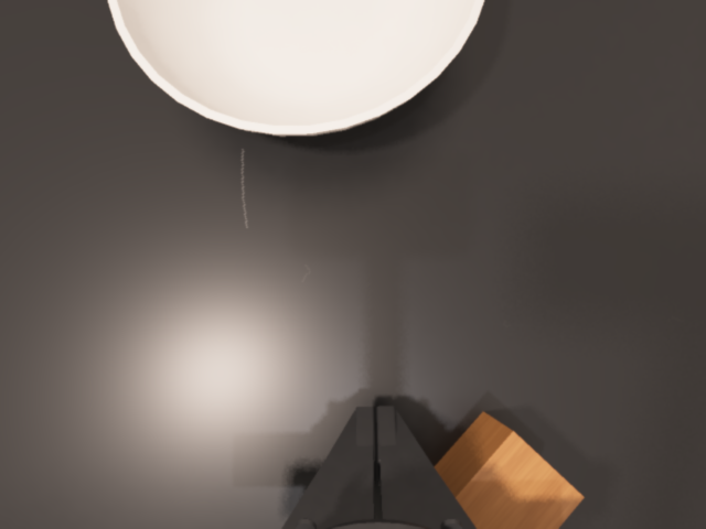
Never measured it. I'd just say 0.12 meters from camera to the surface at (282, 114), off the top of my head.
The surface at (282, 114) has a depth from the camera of 0.19 meters.
